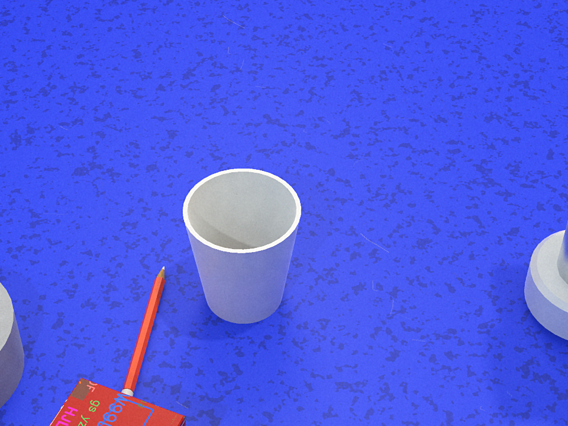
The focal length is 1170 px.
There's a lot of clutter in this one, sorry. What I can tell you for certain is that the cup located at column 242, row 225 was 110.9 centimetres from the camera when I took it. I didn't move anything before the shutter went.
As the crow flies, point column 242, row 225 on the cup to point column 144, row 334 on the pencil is 13.9 centimetres.
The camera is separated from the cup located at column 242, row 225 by 110.9 centimetres.
